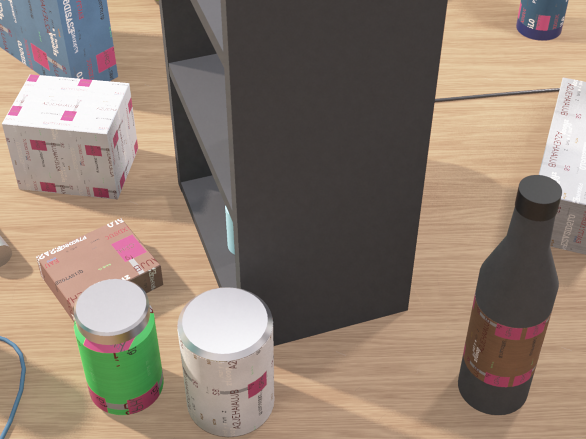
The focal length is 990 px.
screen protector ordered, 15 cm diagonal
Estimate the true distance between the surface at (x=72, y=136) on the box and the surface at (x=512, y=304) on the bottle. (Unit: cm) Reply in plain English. That's roughly 46.7 cm.
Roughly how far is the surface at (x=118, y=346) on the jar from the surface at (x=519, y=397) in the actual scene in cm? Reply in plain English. About 33.1 cm.
